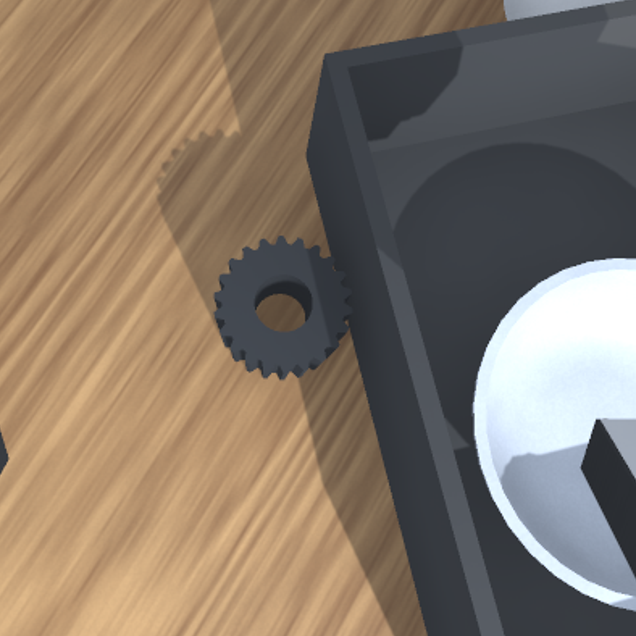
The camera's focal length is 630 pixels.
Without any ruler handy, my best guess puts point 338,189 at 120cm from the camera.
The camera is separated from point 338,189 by 15.6cm.
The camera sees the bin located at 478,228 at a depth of 19cm.
